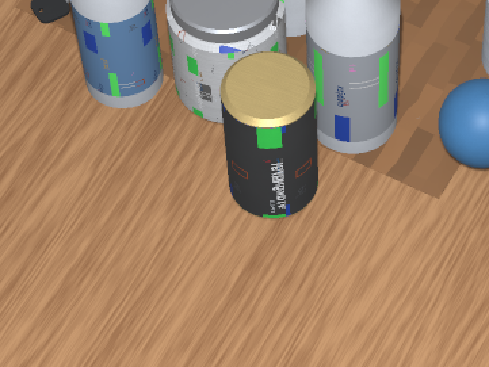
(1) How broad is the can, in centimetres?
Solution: That'd be about 6 cm.
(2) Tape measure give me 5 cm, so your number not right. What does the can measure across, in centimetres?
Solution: Using the given value, 5 cm.
